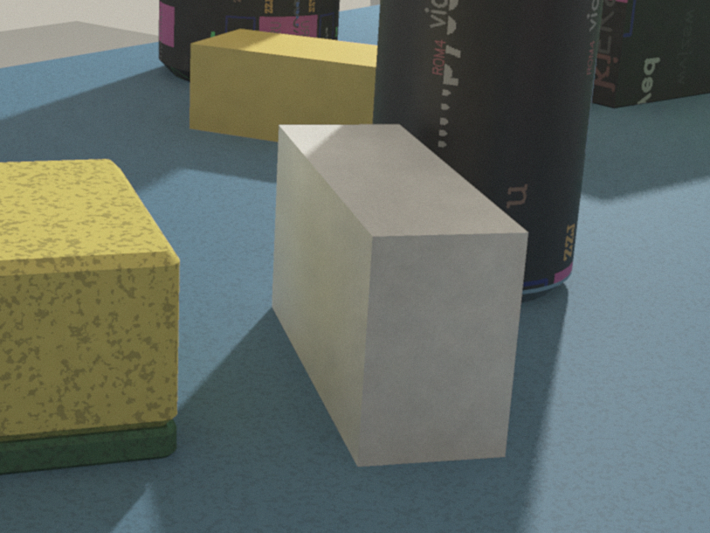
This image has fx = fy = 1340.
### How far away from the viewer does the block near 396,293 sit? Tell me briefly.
233 mm, roughly.

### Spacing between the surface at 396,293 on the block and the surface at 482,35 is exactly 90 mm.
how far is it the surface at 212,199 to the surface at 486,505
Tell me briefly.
188 mm

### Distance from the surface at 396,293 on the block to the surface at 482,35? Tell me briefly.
90 mm

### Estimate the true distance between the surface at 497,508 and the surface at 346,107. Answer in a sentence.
It comes to 244 mm.

